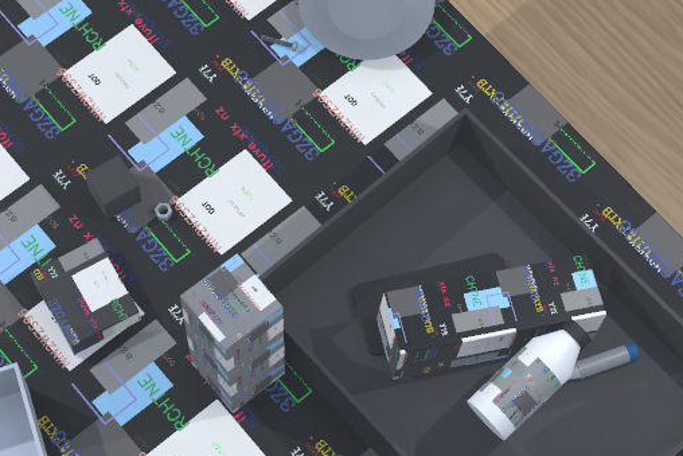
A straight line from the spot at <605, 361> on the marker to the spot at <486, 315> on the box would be 0.14 m long.
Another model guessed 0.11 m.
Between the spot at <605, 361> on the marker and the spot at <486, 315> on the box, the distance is 0.14 m.
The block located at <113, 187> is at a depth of 1.9 m.
